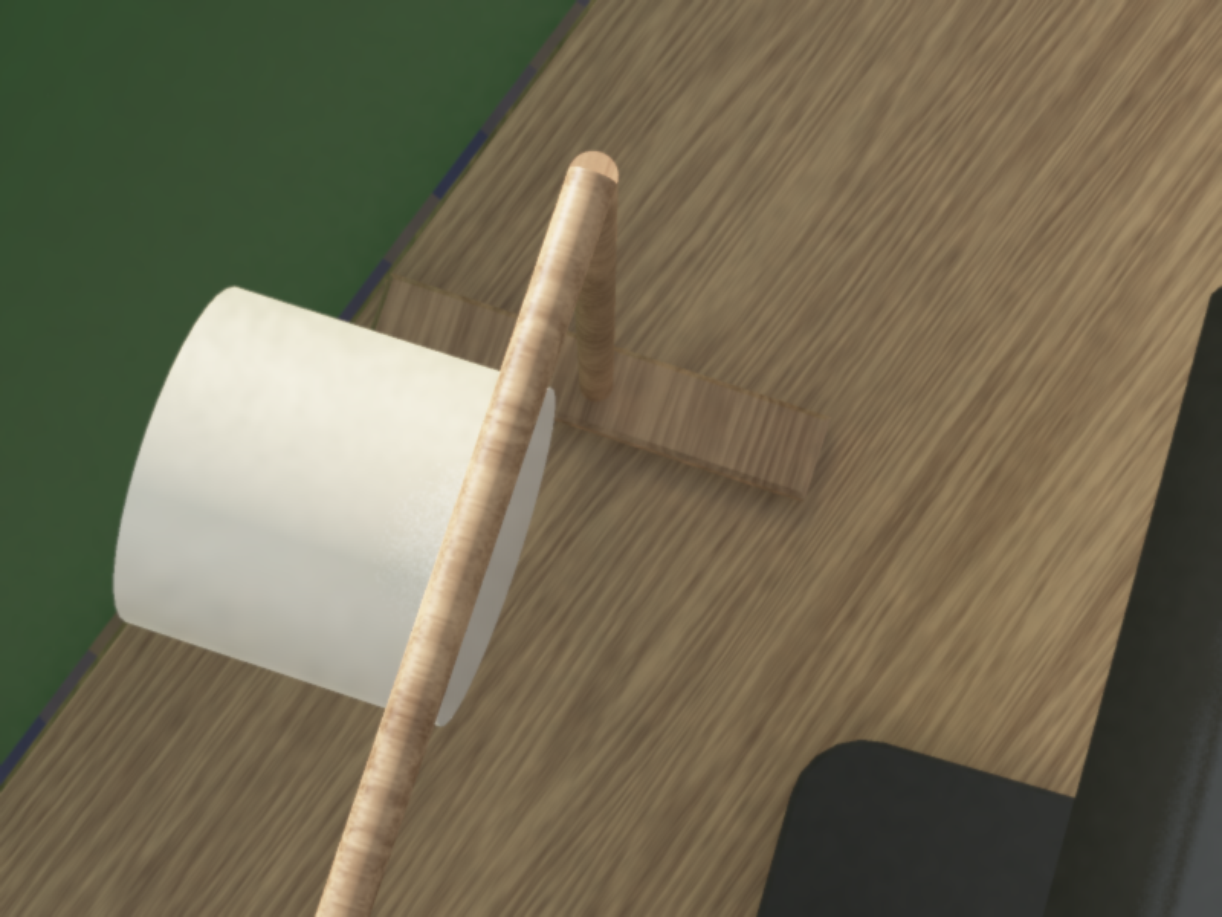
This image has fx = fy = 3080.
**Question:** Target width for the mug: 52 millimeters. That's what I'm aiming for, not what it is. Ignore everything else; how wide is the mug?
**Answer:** about 76 millimeters

